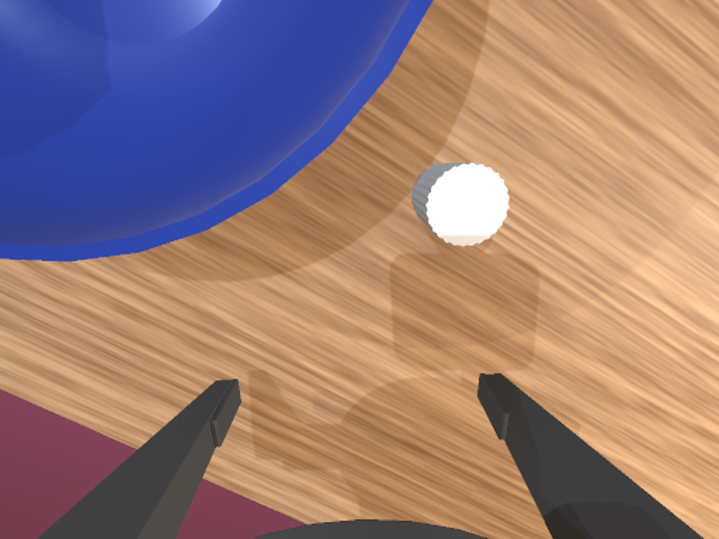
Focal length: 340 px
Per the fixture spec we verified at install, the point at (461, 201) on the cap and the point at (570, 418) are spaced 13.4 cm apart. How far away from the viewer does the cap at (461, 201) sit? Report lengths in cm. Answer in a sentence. The camera is 10.2 cm from the cap at (461, 201).
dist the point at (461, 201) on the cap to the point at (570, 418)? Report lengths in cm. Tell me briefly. According to the information above, 13.4 cm.
